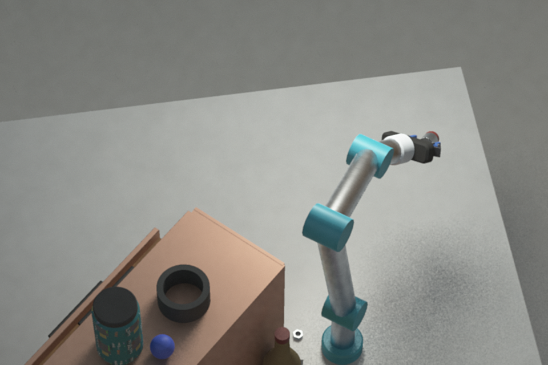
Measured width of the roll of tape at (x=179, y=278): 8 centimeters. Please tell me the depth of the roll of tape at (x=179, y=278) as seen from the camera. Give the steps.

Real size: about 8.0 cm (given)
Edges: (157, 294), (209, 292)
Apparent size = sqrt((209 - 157)^2 + (294 - 292)^2) = 52 px
Focal length: about 1890 px
Depth = focal length * real size / apparent size = 1890 * 8.0 / 52 = 290.8 cm
